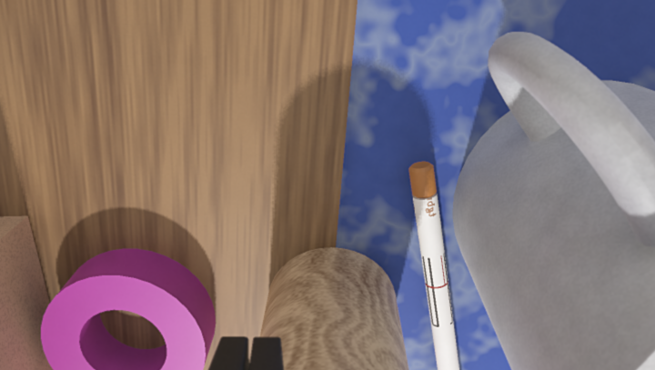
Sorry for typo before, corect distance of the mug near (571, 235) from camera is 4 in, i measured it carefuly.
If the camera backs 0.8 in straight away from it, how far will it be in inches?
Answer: Going by the figure you gave, it's 4.8 in.
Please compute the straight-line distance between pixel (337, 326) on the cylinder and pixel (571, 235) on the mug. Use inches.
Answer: I get 2.3 in.
